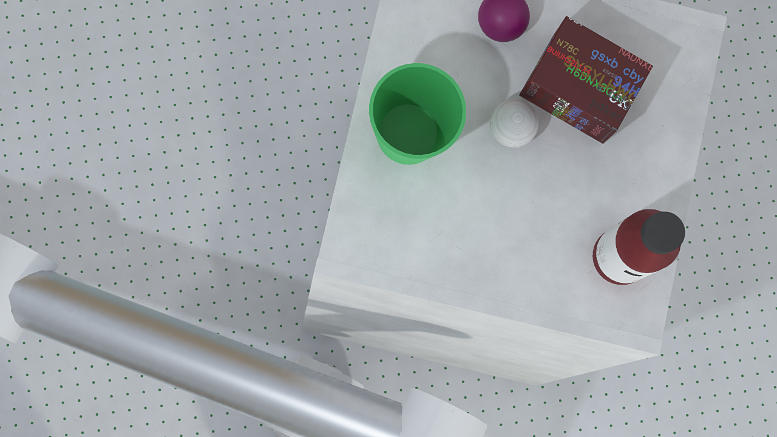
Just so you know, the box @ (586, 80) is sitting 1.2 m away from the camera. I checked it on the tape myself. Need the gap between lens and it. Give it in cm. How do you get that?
Depth = 120.0 cm (as stated)
There's nothing to calculate: the depth is 120.0 cm.
